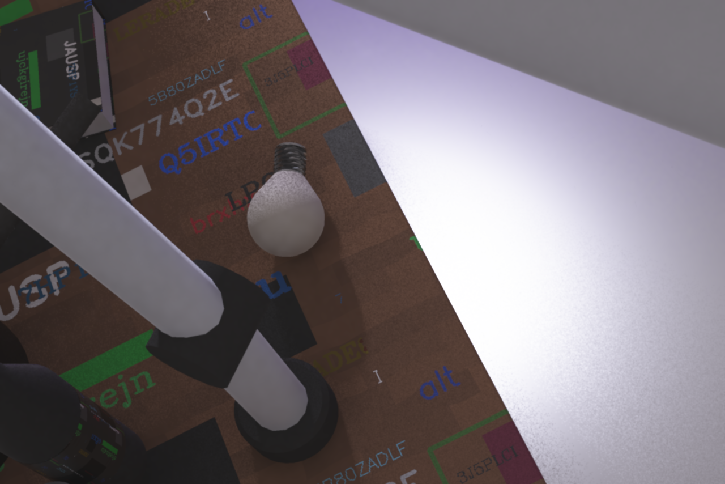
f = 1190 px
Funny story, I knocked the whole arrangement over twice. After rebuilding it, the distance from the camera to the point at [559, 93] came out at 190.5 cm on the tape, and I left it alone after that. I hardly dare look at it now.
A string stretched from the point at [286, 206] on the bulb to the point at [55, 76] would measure 25.9 cm.
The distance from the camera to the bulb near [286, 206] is 83.4 cm.
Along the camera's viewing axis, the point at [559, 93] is 190.5 cm out.
